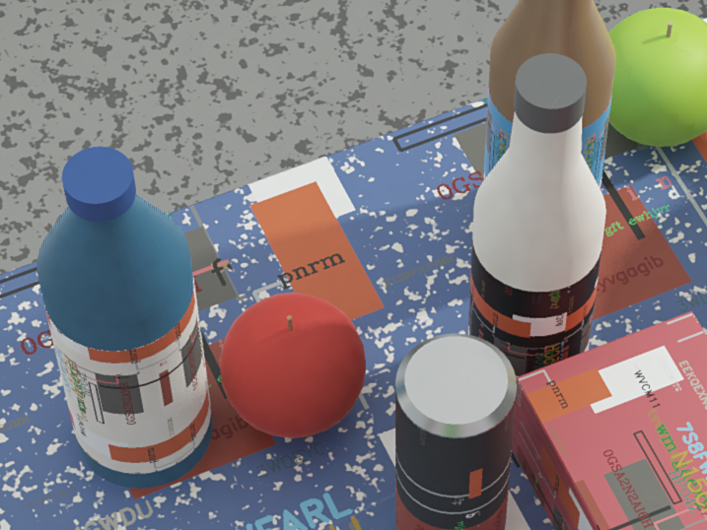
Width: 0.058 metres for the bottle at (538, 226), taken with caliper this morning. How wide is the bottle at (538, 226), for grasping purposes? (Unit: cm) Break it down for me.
Physical span = 5.8 cm (your figure)
There's nothing to calculate: the width is 5.8 cm.
